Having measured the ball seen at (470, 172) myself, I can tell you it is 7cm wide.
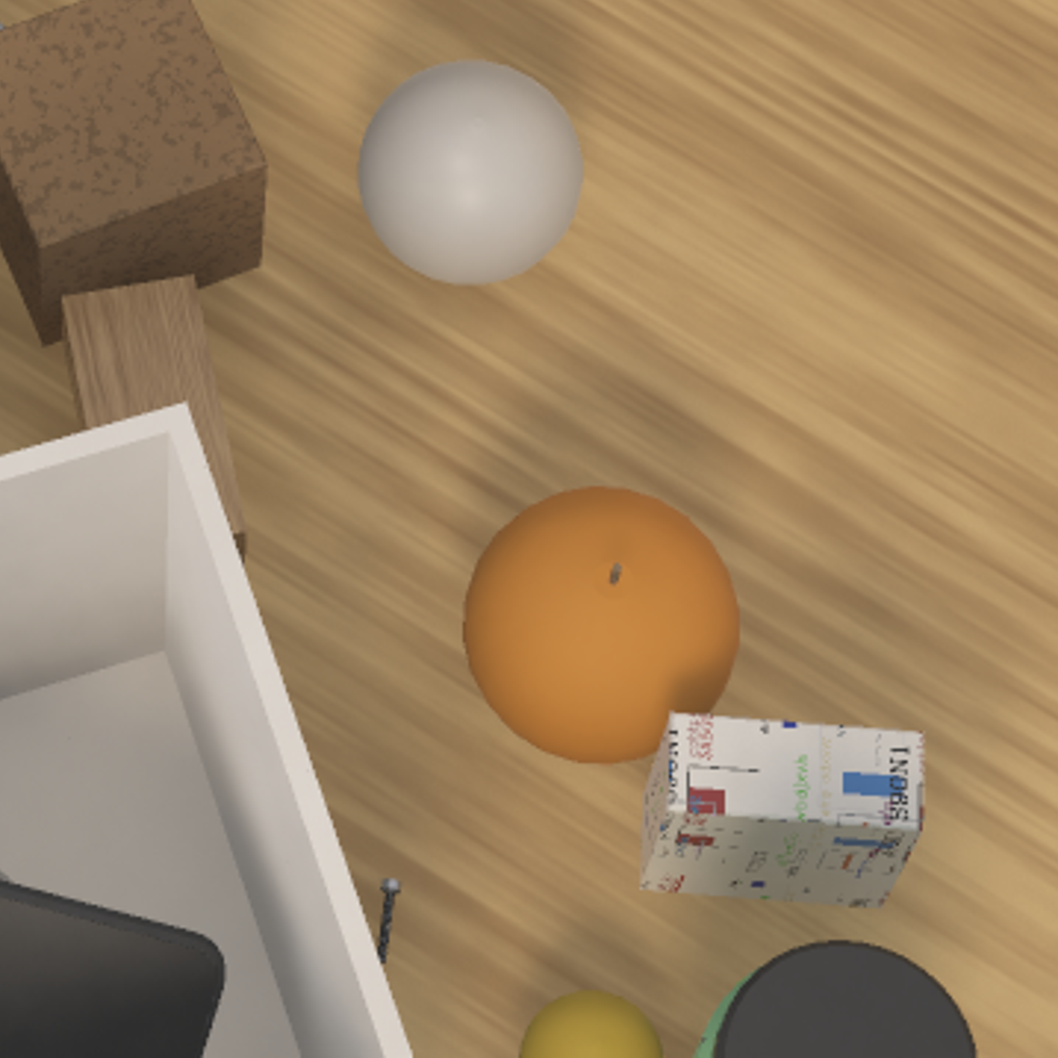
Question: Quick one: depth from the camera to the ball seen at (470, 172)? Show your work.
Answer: Actual size ≈ 7.0 cm, as given
Edges: (390, 251), (550, 91)
Apparent size = √((550 - 390)² + (251 - 91)²) = 226 px
Focal length ≈ 4480 px
Depth = focal length × actual size / apparent size = 4480 × 7.0 / 226 = 138.8 cm
